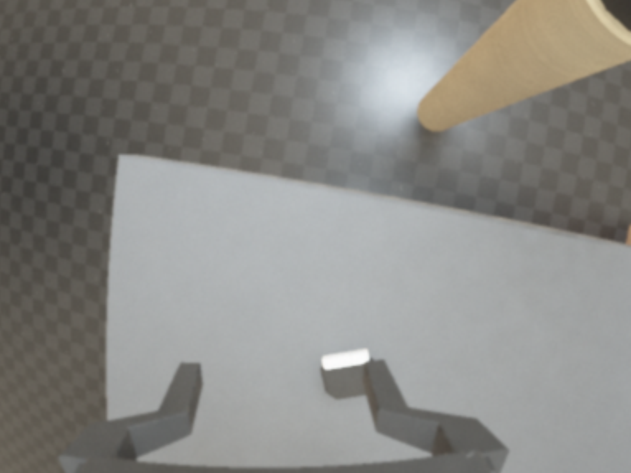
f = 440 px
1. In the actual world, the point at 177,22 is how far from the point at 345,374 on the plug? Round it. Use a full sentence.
Measured in 3D, the distance from the point at 345,374 on the plug to the point at 177,22 is 1 metre.
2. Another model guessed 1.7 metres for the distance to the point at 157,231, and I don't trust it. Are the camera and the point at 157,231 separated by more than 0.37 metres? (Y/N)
N
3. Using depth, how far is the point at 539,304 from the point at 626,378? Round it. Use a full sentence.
As the crow flies, the point at 539,304 to the point at 626,378 is 0.1 metres.
